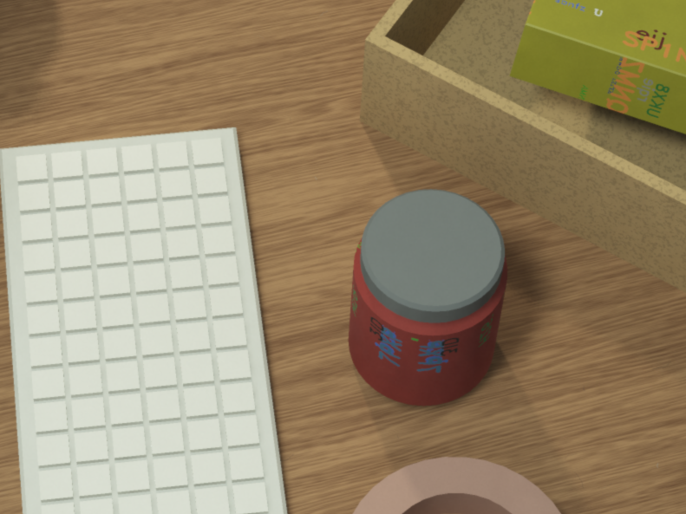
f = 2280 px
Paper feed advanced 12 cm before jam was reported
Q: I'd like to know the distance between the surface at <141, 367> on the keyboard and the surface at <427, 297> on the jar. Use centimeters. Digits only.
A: 16.5
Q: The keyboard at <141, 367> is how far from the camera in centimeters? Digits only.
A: 116.9
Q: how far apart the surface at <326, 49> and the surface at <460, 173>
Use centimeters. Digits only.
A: 11.1
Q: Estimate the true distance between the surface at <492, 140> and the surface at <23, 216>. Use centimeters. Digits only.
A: 25.2
